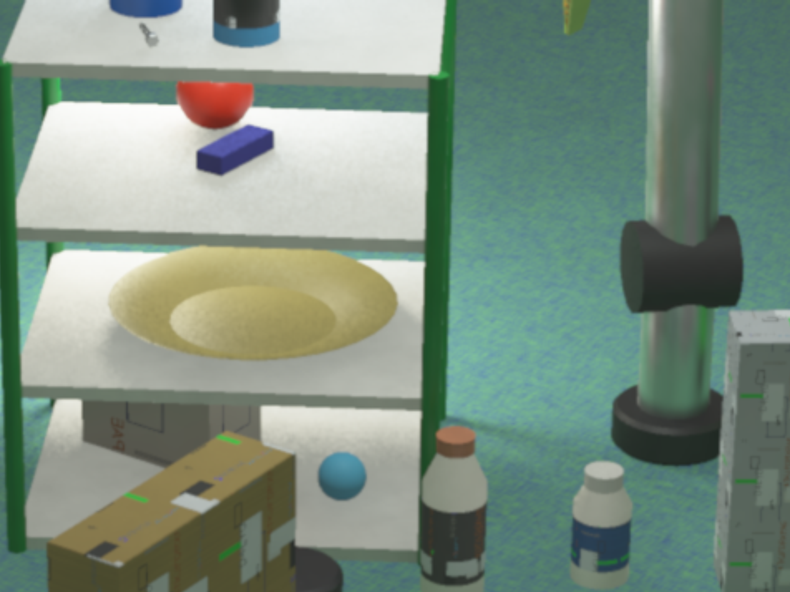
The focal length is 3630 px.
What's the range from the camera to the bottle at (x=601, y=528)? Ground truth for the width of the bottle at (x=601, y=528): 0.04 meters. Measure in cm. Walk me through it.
Actual span ≈ 4.0 cm (your figure)
Opposite edges: (573, 524), (630, 527)
Span in the image = √((630 − 573)² + (527 − 524)²) = 57 px
Depth = focal length × actual span / span in the image = 3630 × 4.0 / 57 = 254.7 cm
